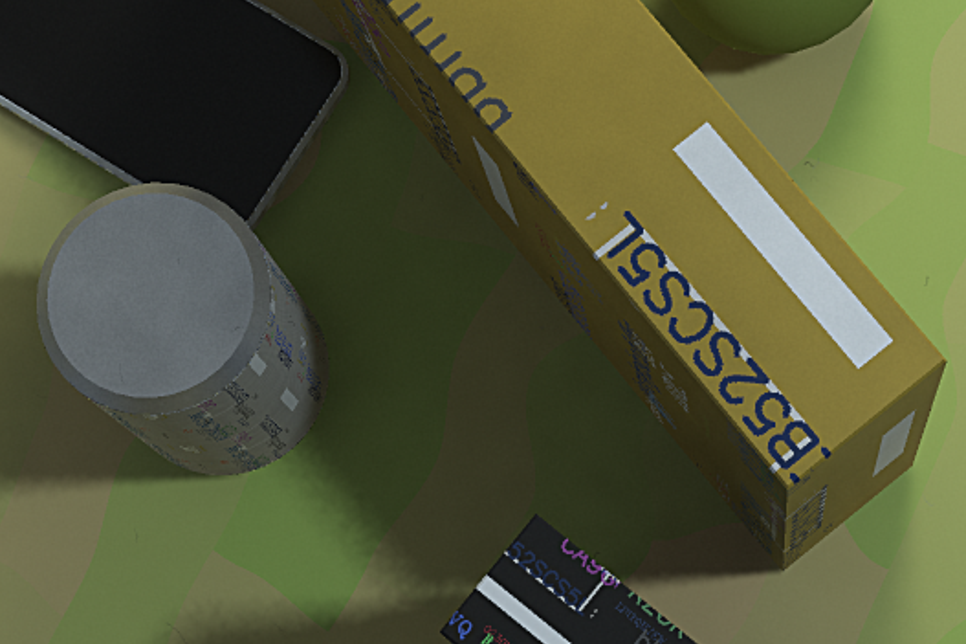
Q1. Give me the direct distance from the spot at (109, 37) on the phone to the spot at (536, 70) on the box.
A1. 23.6 centimeters

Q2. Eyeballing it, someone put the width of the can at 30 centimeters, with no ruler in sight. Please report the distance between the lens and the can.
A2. 81.8 centimeters

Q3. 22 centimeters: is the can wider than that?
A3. no

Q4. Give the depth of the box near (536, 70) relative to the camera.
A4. 77 centimeters

